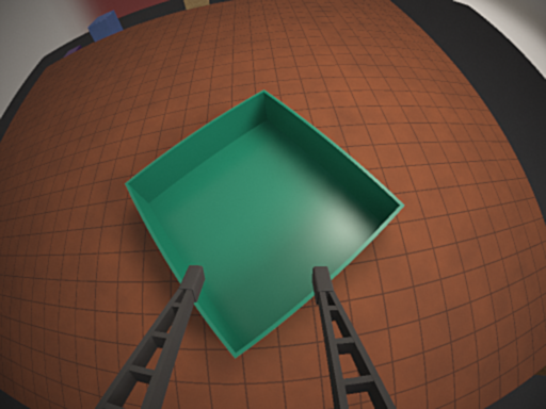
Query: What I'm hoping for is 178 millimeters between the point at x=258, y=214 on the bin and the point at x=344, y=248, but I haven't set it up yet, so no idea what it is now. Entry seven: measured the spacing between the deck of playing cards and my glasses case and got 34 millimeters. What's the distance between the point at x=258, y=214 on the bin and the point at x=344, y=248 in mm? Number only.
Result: 118
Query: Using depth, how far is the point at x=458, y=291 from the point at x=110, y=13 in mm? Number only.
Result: 2138
